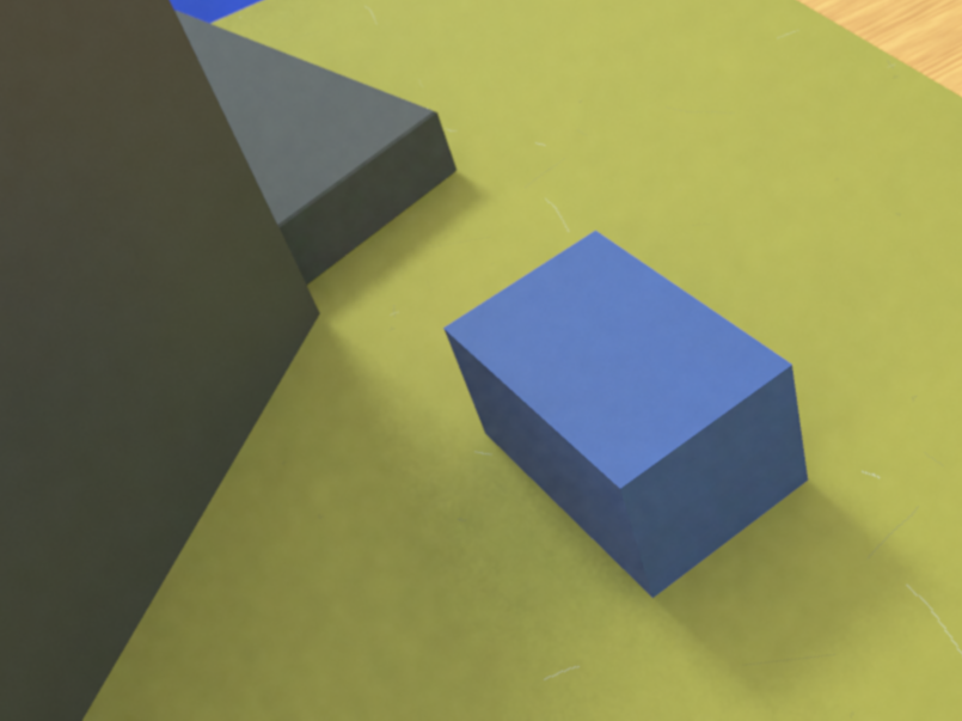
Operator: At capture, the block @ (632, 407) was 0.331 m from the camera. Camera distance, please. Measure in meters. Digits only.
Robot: 0.331
